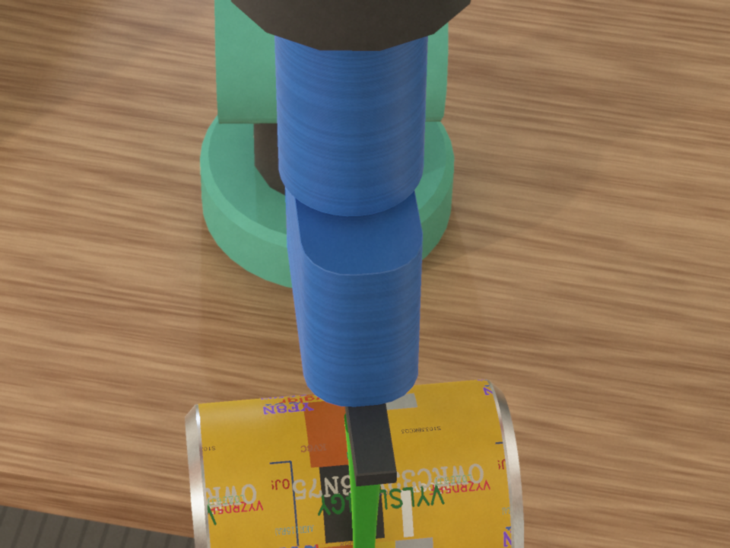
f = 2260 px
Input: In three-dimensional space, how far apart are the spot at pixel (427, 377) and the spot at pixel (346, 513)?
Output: Roughly 0.27 meters.
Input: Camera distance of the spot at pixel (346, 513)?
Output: Roughly 0.75 meters.
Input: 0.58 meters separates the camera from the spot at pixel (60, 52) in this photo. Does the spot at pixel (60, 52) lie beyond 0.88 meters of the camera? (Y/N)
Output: N.
